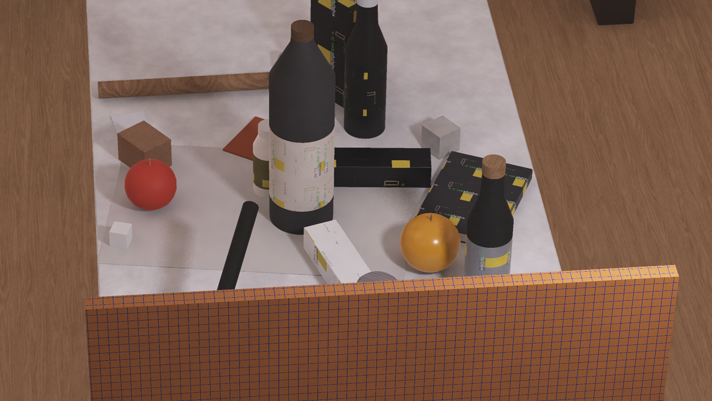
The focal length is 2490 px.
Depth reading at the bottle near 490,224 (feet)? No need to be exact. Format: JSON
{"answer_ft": 10}
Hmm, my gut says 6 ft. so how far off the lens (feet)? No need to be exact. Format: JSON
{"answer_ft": 10}
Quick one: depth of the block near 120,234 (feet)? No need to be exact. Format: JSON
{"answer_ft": 11}
